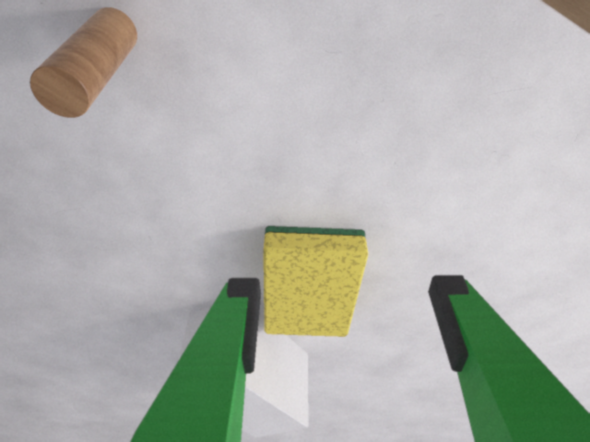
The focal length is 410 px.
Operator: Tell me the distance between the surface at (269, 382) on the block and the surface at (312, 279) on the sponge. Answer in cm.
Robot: 10.9
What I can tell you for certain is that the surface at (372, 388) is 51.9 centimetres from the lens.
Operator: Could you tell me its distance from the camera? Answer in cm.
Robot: 51.9
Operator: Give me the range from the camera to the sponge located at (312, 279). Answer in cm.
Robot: 32.4
